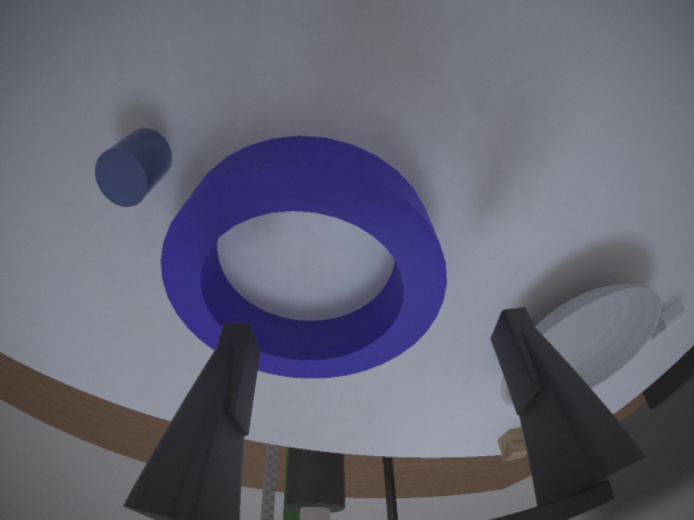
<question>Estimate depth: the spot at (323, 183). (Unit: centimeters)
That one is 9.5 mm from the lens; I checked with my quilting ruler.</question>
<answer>About 9.5 cm, going by the photo. Is 9.5 mm a typo?</answer>
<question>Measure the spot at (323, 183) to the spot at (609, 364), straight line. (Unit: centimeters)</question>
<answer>23.5 cm.</answer>
